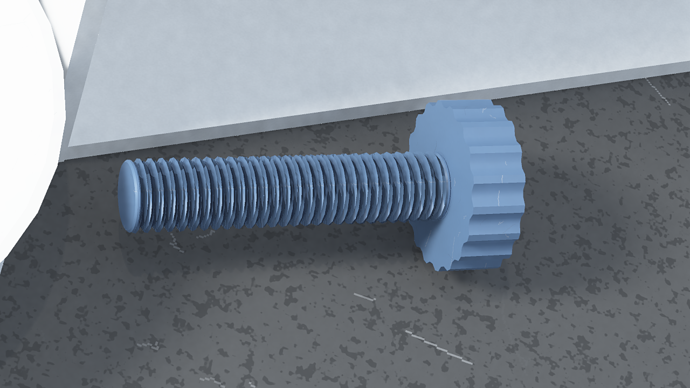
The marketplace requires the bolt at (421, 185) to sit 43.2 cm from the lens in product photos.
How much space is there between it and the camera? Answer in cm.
The camera is separated from the bolt at (421, 185) by 54 centimetres.

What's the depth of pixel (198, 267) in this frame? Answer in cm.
The camera is separated from pixel (198, 267) by 54.1 centimetres.

